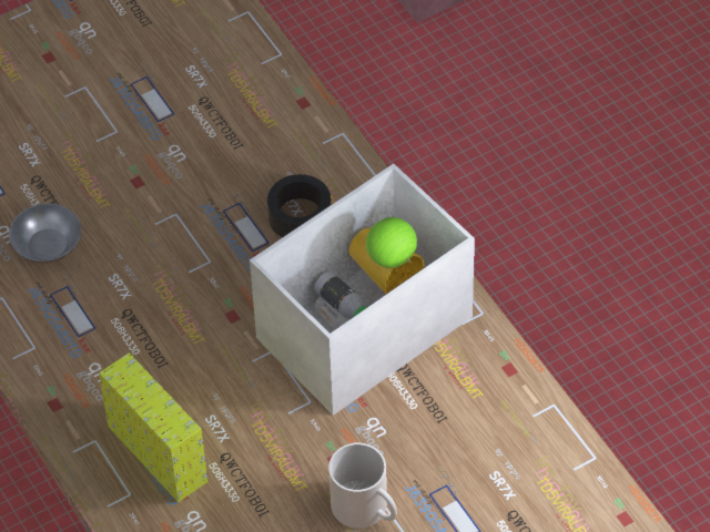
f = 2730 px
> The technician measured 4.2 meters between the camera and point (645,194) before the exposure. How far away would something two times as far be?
8.4 meters
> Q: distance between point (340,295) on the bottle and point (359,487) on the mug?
0.24 meters
